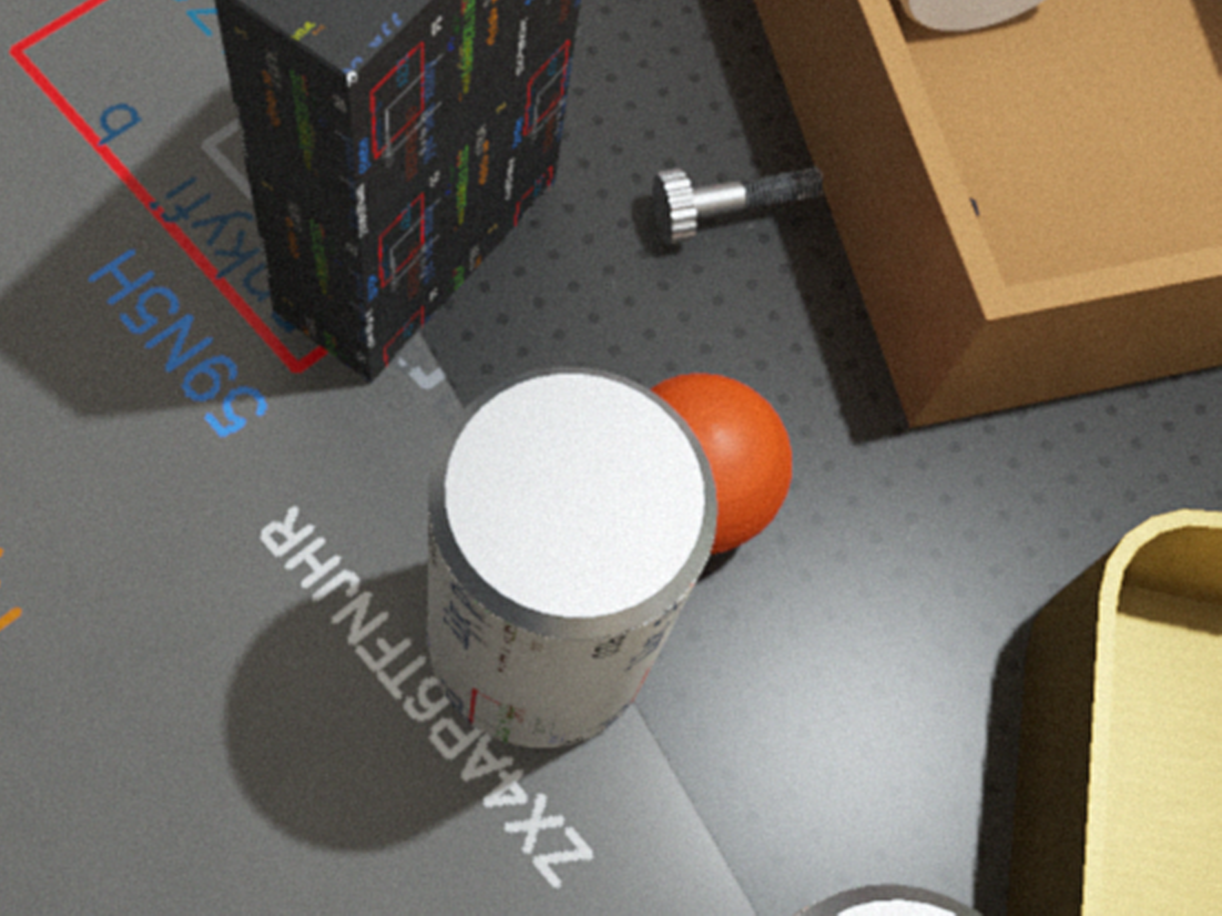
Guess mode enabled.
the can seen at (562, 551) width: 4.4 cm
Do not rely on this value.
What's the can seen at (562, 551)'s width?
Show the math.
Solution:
Depth ≈ 35.1 cm
Edges: (429, 556), (706, 556)
Size in the image = 706 - 429 = 277 px
Focal length ≈ 1570 px
Actual size = depth × size in the image / focal length = 35.1 × 277 / 1570 = 6.2 cm
